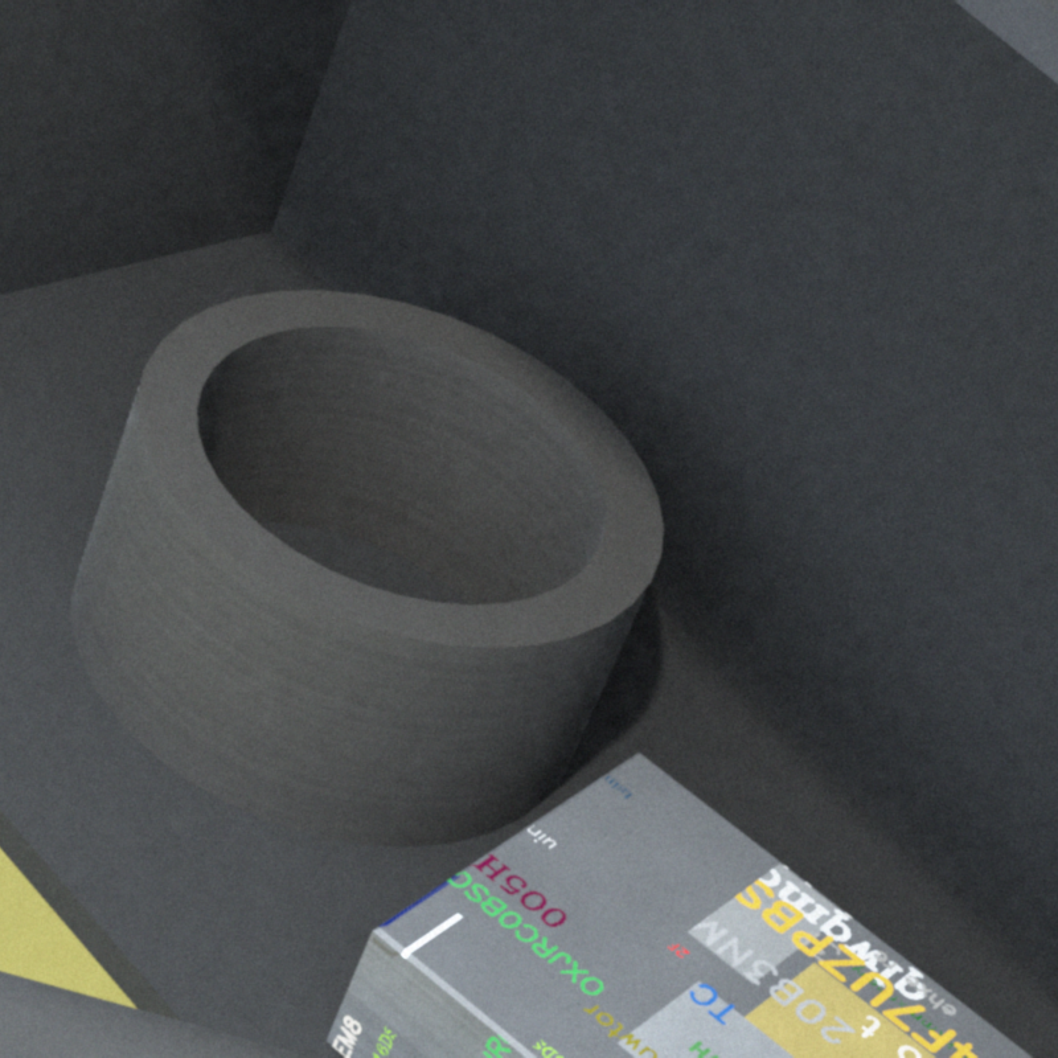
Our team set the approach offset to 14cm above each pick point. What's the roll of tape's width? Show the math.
Depth ≈ 68.3 cm
Edge pixels: (113, 463), (608, 675)
Size in pixels = √((608 - 113)² + (675 - 463)²) = 538 px
Focal length ≈ 3880 px
Physical size = depth × size in pixels / focal length = 68.3 × 538 / 3880 = 9.5 cm
